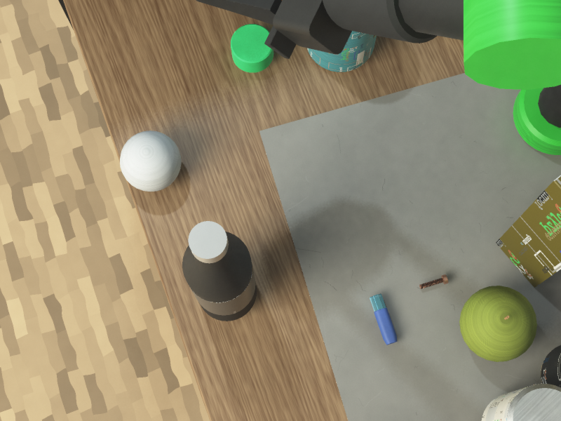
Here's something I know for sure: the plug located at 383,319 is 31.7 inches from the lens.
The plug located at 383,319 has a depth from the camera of 31.7 inches.
